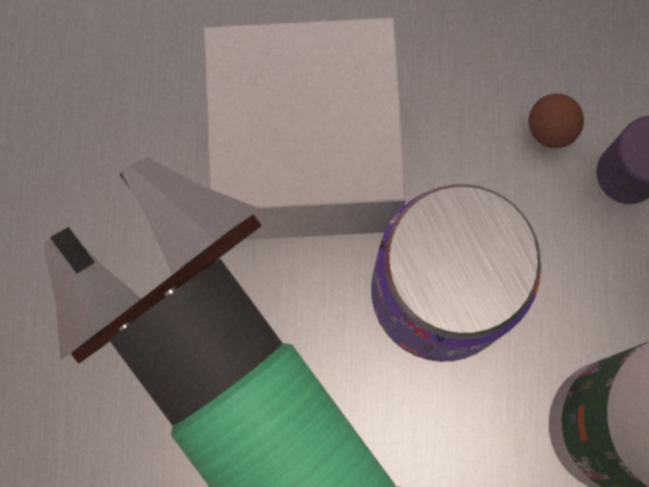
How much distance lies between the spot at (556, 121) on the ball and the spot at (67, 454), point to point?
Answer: Approximately 34.1cm.
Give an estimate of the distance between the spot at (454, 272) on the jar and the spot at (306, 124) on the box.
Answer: Approximately 11.5cm.
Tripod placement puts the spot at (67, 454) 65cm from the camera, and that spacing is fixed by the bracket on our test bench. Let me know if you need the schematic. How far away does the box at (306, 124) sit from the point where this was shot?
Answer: Approximately 59.7cm.
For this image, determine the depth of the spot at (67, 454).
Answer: 65cm.
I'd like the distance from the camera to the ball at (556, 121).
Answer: Approximately 65.2cm.
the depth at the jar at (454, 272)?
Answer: Approximately 55.9cm.
